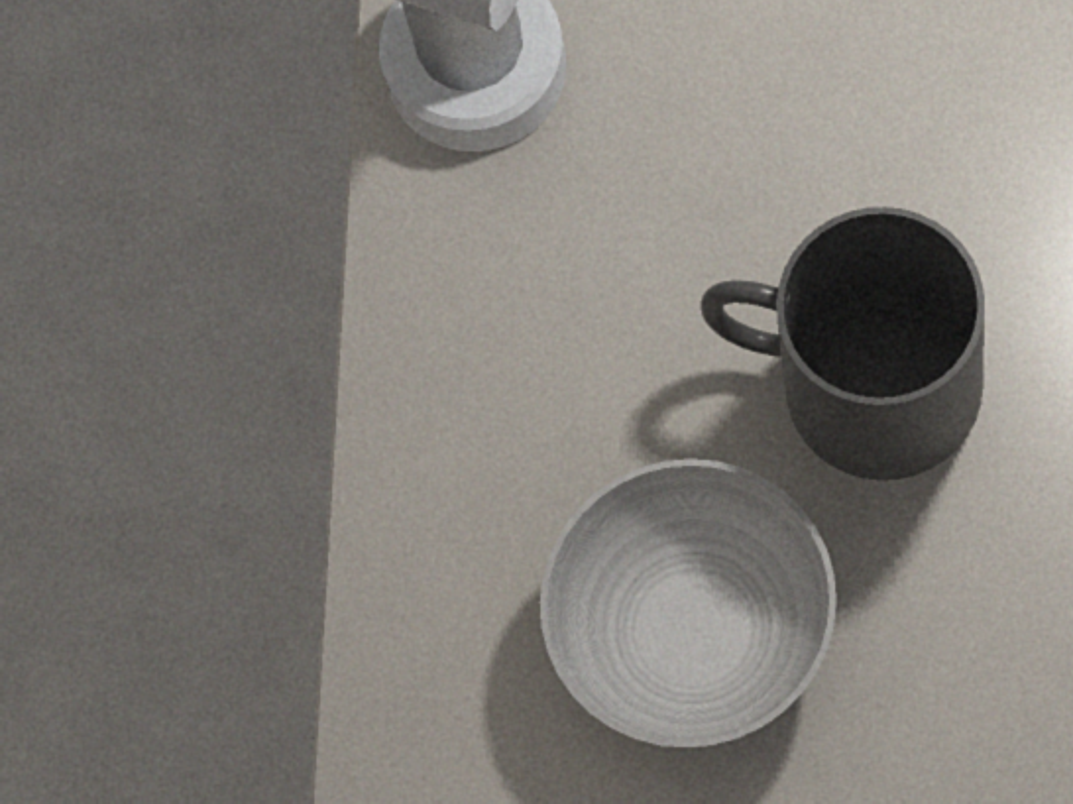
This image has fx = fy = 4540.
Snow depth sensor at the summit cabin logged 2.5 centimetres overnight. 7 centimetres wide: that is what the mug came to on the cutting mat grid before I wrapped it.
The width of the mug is 7 centimetres.
